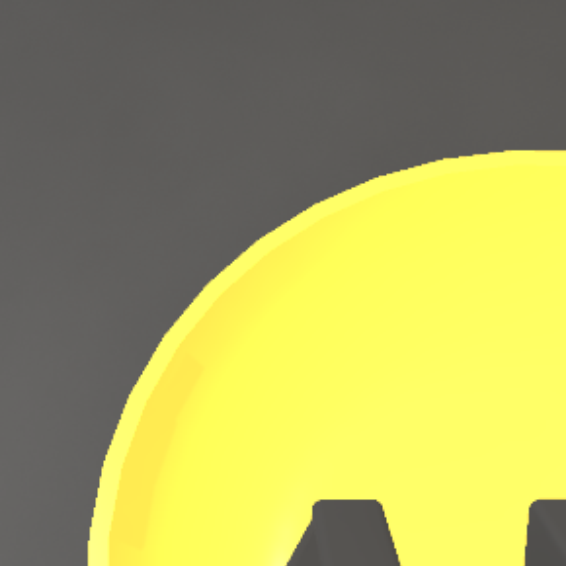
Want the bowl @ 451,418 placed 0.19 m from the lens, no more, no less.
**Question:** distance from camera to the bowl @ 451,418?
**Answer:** Around 0.17 m

